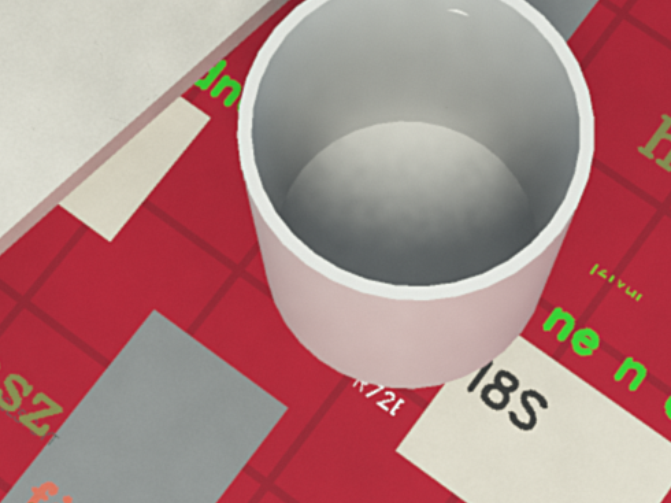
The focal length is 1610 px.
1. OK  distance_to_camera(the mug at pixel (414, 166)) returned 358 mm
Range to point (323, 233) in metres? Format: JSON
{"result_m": 0.354}
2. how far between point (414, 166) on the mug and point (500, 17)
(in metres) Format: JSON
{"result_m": 0.068}
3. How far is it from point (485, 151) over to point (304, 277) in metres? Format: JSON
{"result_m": 0.086}
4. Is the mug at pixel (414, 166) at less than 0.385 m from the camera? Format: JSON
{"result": true}
